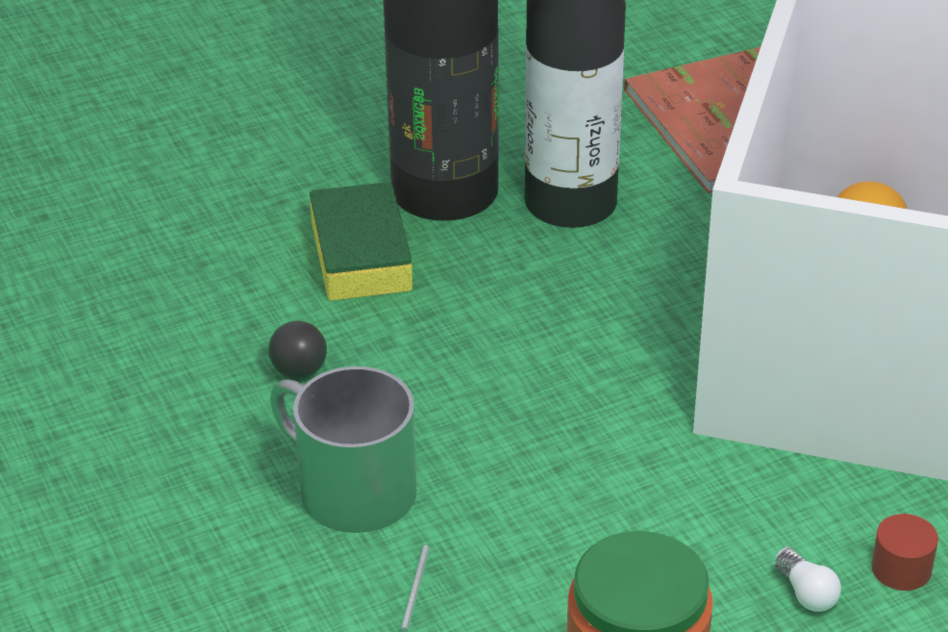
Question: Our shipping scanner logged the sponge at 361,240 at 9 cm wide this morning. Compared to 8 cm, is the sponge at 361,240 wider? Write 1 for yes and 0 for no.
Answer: 1

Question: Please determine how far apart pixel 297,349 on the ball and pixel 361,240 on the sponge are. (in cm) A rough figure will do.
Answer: 18 cm

